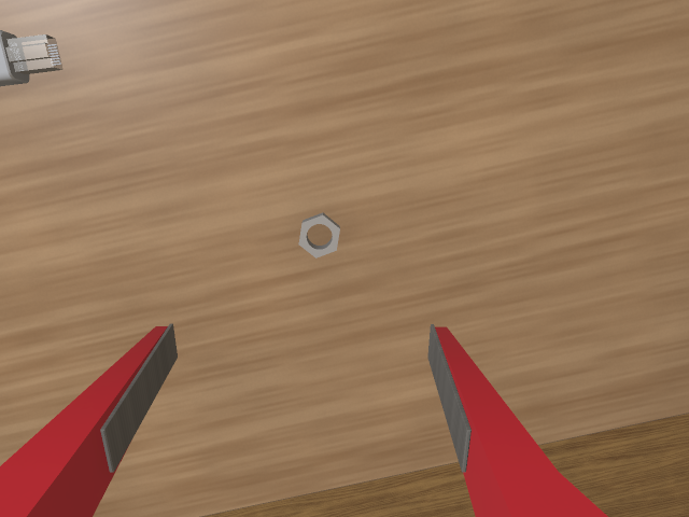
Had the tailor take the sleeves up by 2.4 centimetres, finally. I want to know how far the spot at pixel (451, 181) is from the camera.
20.9 centimetres
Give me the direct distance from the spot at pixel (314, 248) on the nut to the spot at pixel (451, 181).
6.5 centimetres
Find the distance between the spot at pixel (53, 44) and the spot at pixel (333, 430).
19.9 centimetres
